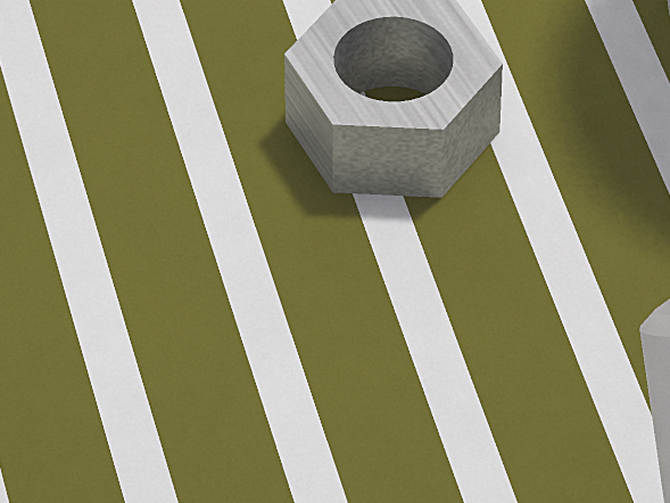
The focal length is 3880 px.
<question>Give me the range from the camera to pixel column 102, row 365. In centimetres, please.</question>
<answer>Around 63.4 cm</answer>
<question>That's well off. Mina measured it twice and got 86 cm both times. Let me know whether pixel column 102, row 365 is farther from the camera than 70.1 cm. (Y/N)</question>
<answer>Y</answer>
